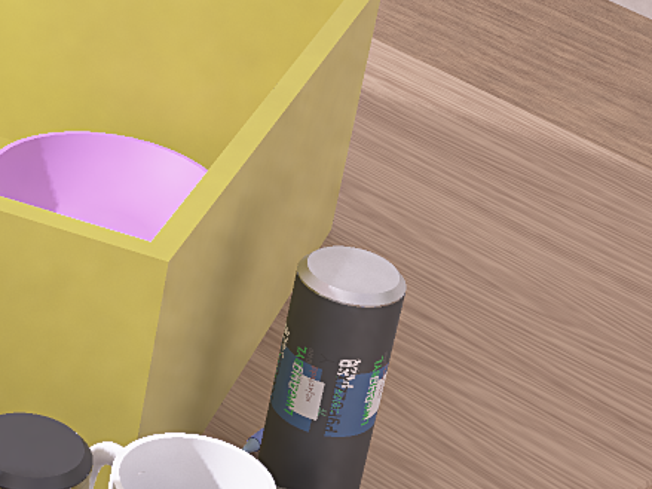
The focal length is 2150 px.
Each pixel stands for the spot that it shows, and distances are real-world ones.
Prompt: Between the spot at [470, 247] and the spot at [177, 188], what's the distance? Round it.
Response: 0.19 m

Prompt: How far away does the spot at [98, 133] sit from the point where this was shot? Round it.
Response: 1.34 m

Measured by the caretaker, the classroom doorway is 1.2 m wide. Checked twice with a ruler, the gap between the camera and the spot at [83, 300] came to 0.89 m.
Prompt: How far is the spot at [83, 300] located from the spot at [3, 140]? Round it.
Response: 0.42 m

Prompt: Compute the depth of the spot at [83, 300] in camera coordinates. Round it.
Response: 0.89 m

